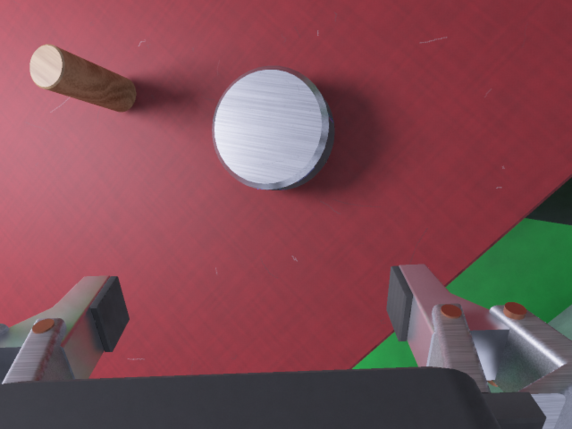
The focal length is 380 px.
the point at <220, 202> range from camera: 0.308 meters.
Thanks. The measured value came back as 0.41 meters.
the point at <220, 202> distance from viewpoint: 0.41 meters.
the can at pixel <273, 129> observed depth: 0.342 meters.
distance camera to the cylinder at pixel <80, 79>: 0.356 meters.
